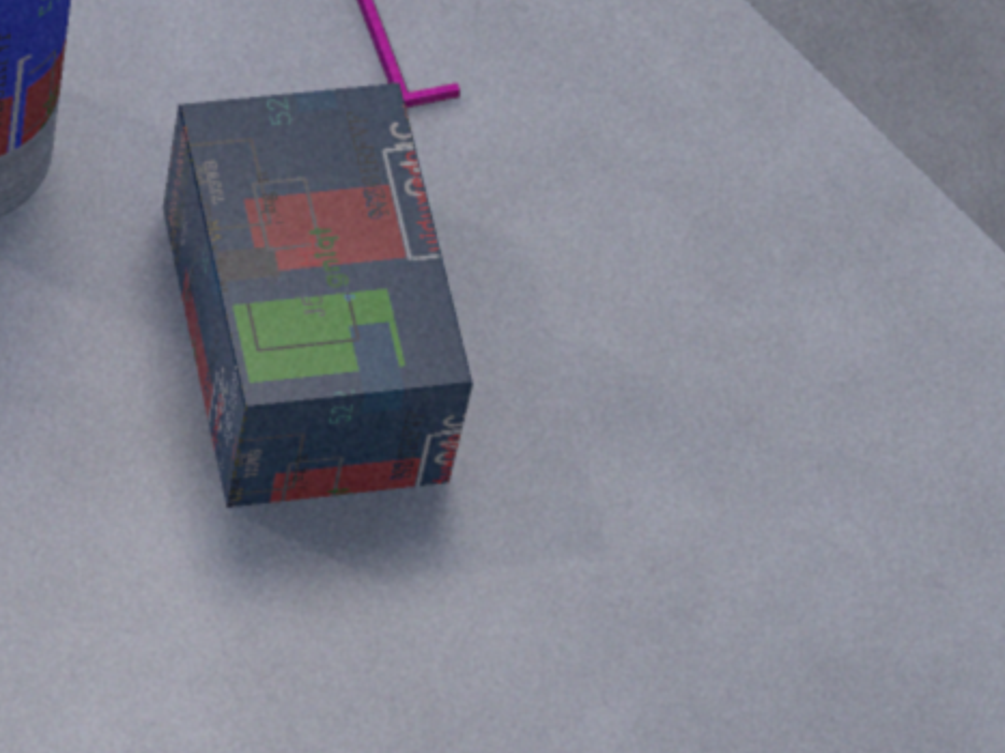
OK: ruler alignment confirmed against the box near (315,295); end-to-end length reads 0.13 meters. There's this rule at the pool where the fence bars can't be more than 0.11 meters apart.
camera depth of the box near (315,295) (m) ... 1.79
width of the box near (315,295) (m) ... 0.08
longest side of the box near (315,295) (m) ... 0.13
